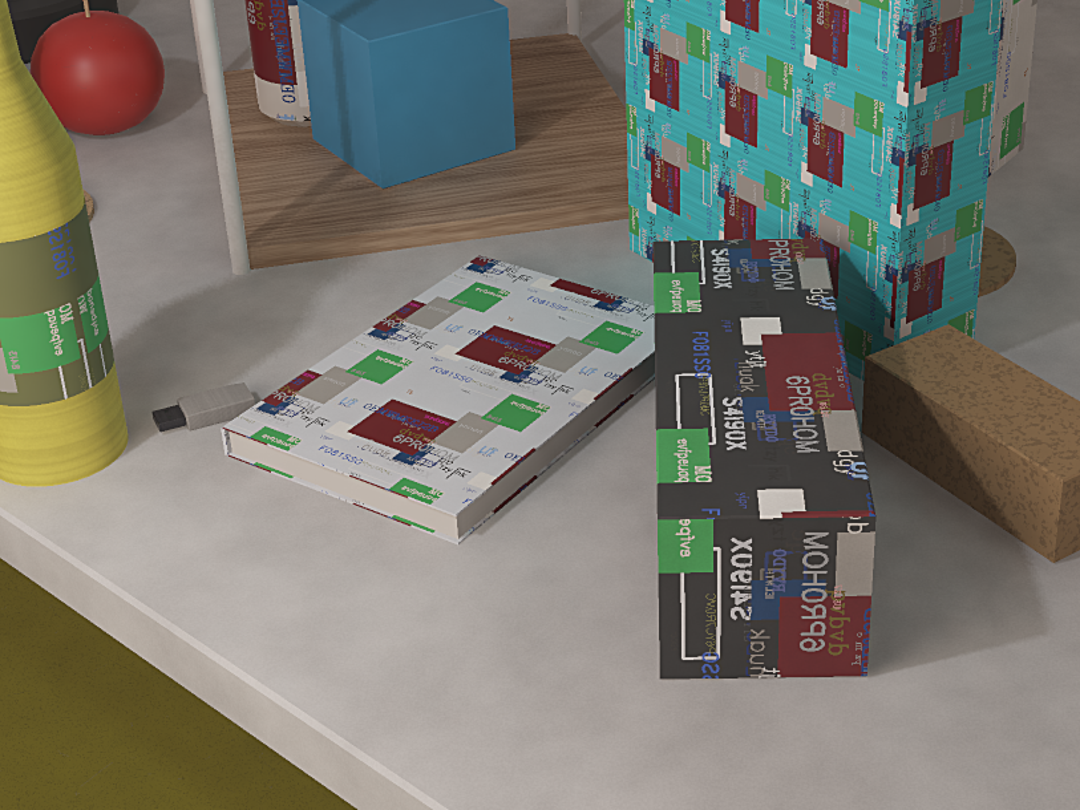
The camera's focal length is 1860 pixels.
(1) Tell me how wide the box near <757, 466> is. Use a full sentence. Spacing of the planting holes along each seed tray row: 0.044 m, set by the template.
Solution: The true width of the box near <757, 466> is 0.074 m.
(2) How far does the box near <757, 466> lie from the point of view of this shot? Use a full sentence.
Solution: The camera is separated from the box near <757, 466> by 0.659 m.
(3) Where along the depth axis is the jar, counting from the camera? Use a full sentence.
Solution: The distance between the lens and the jar is 1.038 m.
